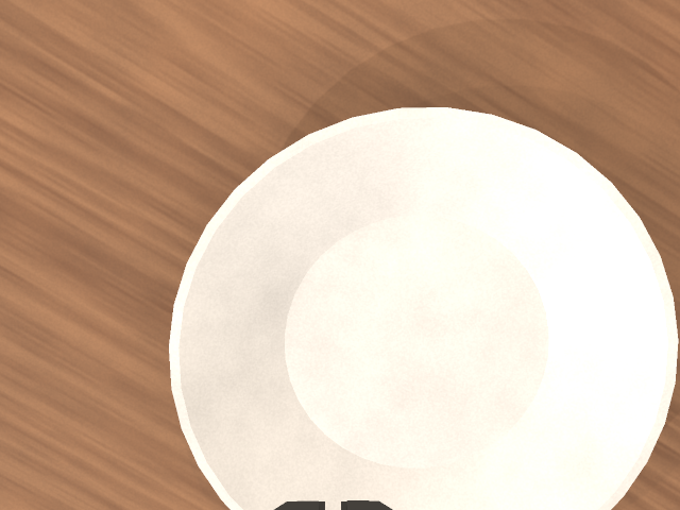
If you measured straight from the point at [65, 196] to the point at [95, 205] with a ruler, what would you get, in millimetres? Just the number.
10
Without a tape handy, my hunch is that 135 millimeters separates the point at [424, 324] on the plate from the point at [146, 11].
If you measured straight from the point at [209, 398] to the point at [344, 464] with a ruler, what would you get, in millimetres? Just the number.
52
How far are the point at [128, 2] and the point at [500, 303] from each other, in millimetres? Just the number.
149
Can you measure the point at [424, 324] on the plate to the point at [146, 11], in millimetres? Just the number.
130
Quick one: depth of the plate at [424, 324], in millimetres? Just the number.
249
